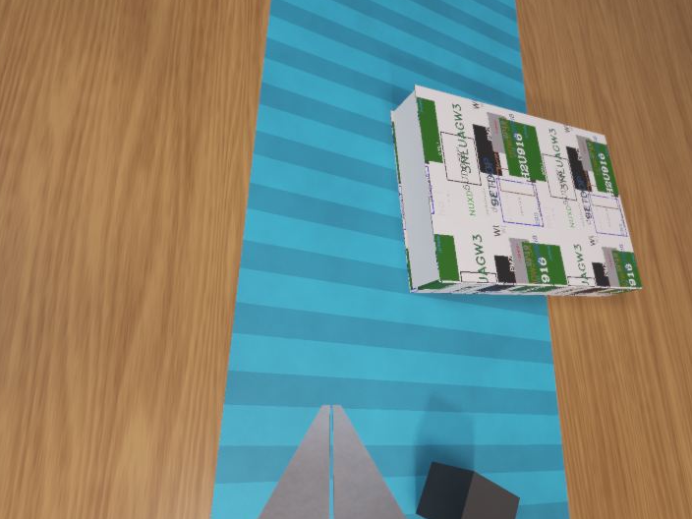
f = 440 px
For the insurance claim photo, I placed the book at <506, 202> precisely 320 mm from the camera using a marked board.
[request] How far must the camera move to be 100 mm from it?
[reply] 220 mm.
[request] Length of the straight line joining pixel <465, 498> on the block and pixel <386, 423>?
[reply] Roughly 59 mm.
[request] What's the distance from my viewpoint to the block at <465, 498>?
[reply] Roughly 237 mm.
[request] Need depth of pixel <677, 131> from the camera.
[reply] Roughly 542 mm.
